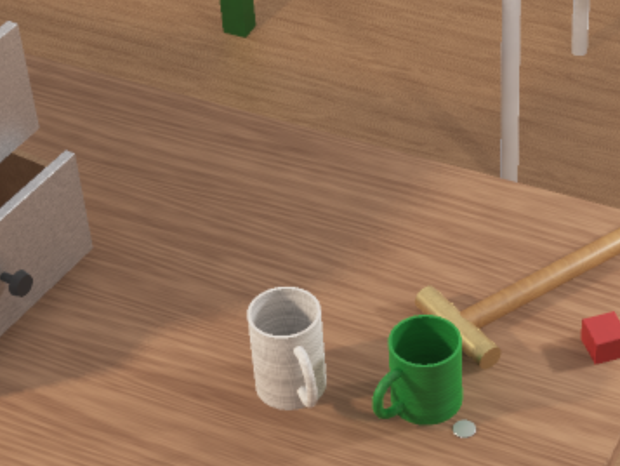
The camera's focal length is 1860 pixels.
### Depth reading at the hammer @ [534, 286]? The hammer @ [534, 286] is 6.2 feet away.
6.2 feet

